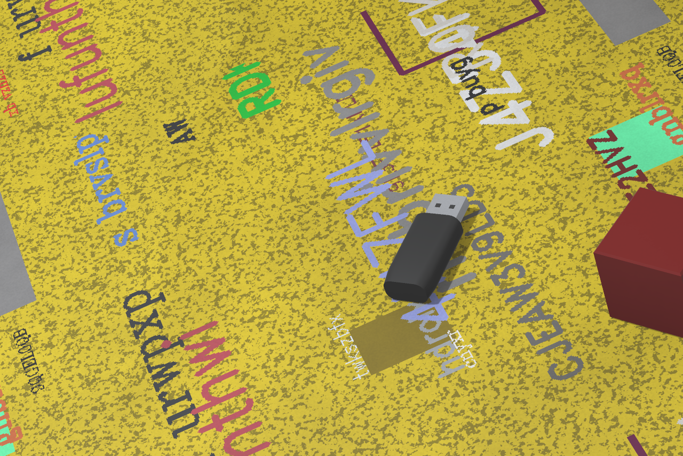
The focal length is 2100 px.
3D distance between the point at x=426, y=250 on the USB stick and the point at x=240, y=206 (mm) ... 88
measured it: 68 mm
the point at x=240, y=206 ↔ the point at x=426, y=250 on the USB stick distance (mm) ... 68
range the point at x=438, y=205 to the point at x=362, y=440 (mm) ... 76
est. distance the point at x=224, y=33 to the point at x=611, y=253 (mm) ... 189
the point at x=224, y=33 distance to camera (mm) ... 648
